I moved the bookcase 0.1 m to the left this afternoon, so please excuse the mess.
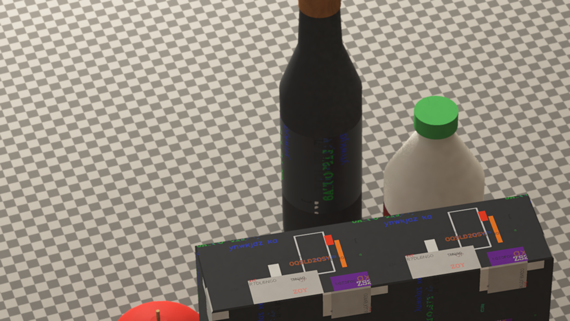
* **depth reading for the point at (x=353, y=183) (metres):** 1.8
